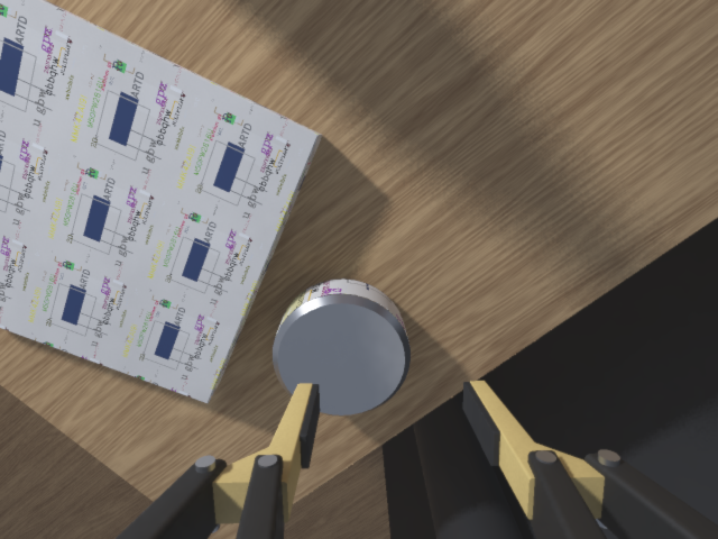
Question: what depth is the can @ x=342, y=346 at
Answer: Looks like 240 mm.

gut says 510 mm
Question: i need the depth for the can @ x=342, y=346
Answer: 240 mm, roughly.

